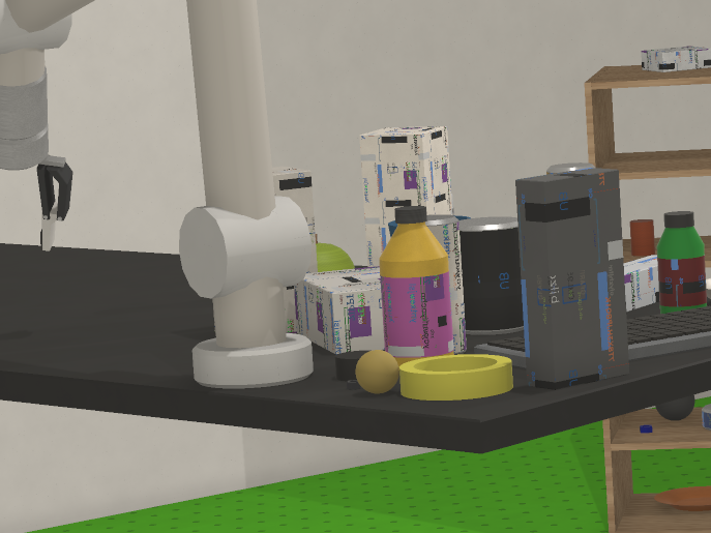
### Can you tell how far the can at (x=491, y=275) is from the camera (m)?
About 3.29 m

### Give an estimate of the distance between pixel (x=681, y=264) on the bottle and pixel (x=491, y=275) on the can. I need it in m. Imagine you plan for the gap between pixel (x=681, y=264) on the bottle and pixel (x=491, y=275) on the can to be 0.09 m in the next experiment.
About 0.19 m

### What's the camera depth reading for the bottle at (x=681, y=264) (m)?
About 3.3 m

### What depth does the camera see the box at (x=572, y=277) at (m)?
About 2.98 m

